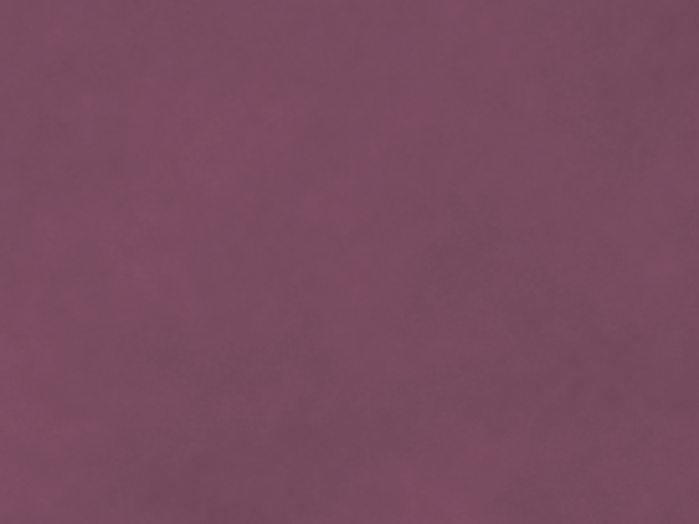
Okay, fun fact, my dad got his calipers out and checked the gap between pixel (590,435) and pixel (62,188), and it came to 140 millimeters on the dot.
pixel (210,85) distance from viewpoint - 572 millimeters
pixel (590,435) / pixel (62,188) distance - 140 millimeters
